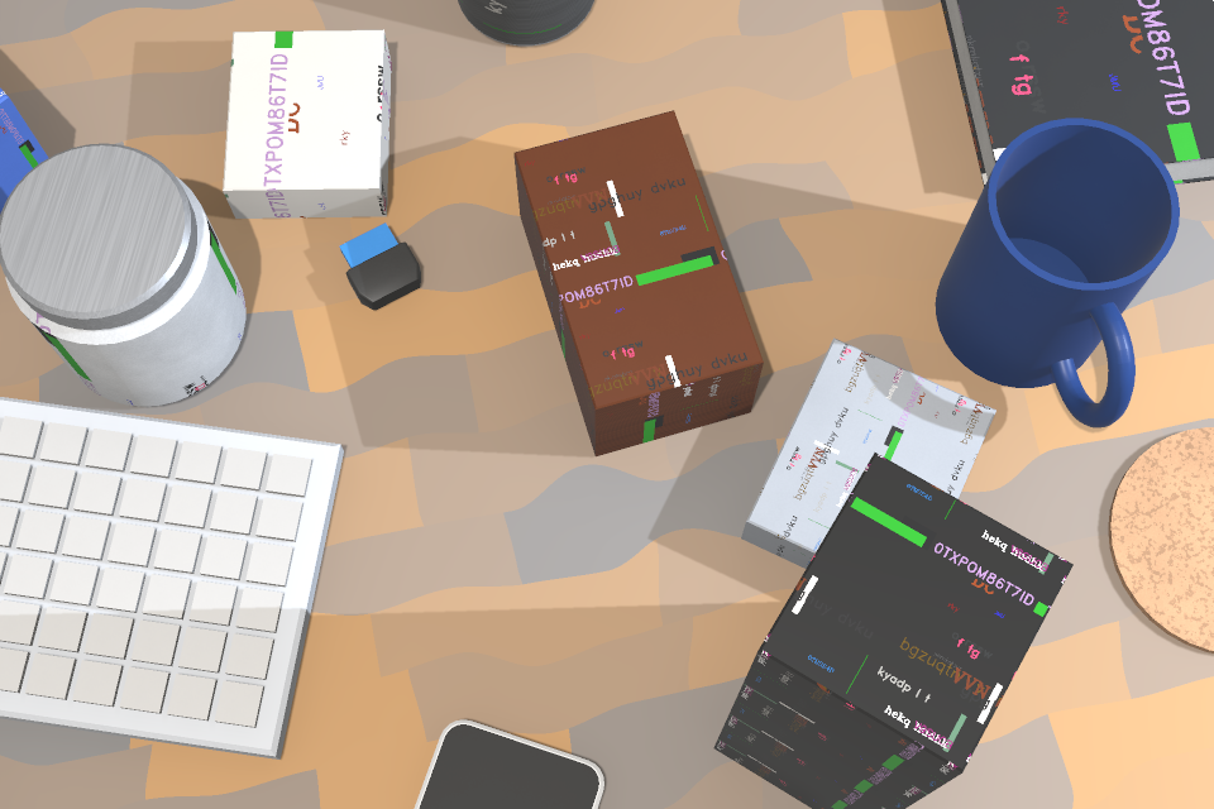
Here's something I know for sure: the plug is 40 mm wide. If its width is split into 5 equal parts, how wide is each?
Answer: 8 mm.
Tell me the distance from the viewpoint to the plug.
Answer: 985 mm.
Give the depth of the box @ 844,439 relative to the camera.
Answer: 928 mm.
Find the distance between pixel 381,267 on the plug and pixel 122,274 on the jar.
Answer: 173 mm.
